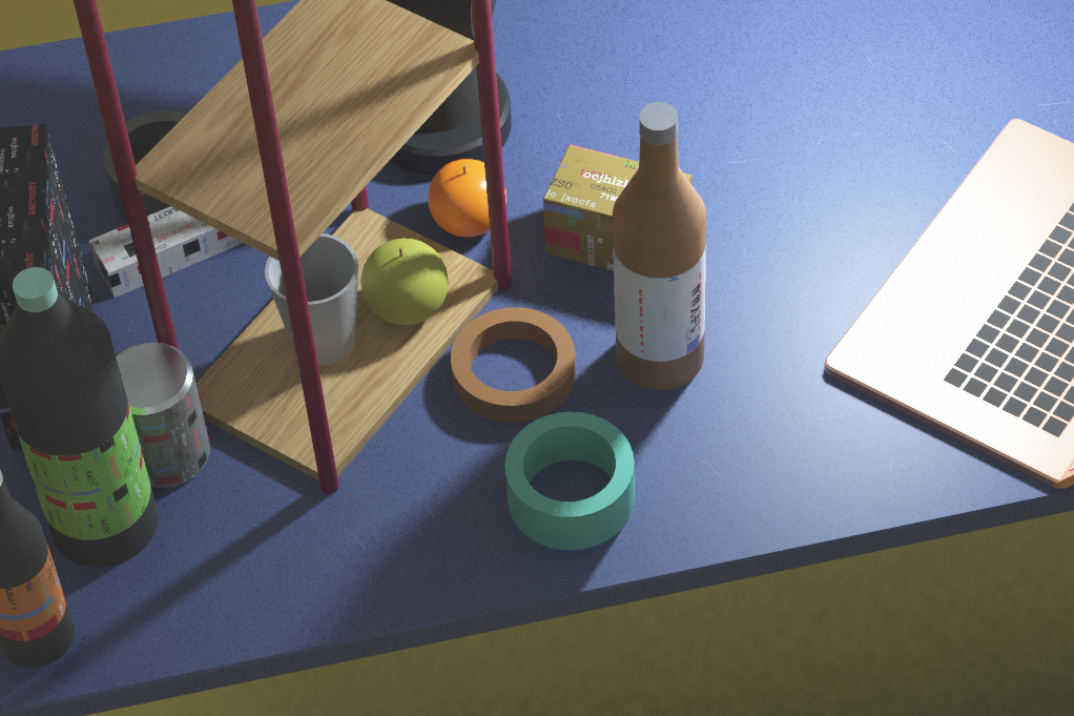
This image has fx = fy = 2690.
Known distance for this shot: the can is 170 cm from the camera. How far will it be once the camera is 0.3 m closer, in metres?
1.4
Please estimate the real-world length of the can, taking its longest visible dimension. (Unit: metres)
0.1
